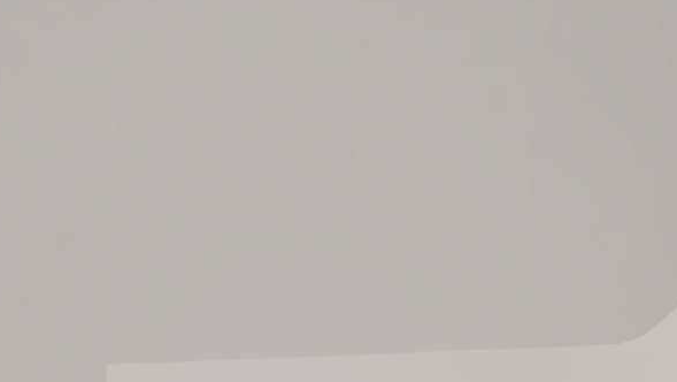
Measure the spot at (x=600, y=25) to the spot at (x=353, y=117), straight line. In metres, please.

about 0.04 m

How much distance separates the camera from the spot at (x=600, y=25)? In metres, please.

about 0.29 m

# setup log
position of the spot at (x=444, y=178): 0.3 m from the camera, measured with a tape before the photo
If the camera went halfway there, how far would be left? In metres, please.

0.15 m

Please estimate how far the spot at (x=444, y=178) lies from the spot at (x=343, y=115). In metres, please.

about 0.02 m

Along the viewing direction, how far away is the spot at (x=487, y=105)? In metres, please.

about 0.3 m

